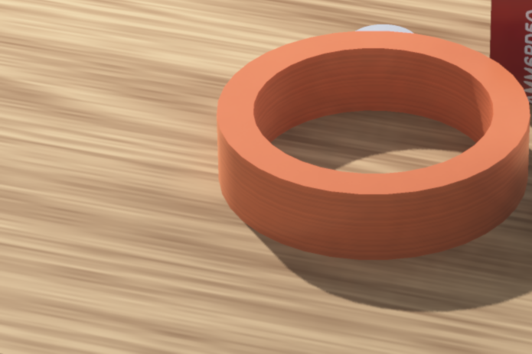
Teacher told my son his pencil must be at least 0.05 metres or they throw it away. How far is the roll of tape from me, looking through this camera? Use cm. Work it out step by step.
Physical span ~ 9.7 cm
Edges: (217, 145), (528, 145)
Span in the image = 528 - 217 = 311 px
Focal length ~ 2840 px
Depth = focal length * physical span / span in the image = 2840 * 9.7 / 311 = 88.6 cm
